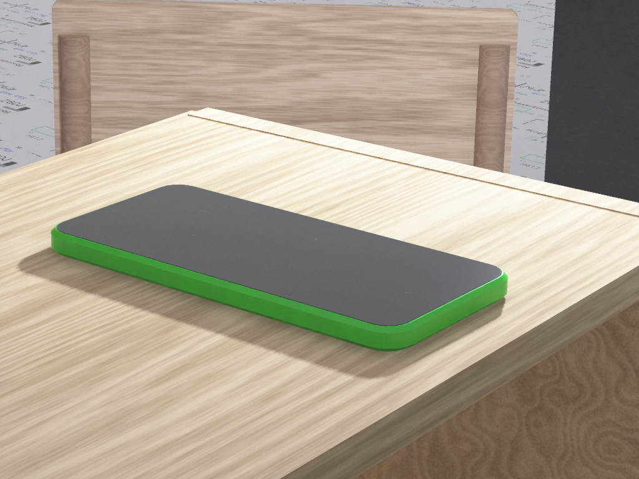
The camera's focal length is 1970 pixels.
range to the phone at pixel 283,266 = 635 mm
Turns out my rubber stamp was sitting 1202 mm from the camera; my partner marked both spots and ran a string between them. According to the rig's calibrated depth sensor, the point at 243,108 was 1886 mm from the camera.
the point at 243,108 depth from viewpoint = 1886 mm
